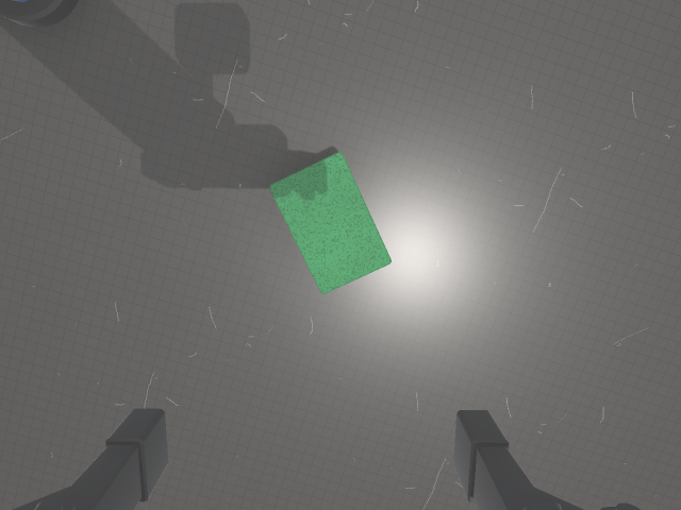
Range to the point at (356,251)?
roughly 406 millimeters

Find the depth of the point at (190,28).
roughly 405 millimeters

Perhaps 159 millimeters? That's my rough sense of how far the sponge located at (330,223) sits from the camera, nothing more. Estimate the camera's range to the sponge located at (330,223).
roughly 402 millimeters

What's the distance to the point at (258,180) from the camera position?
roughly 428 millimeters

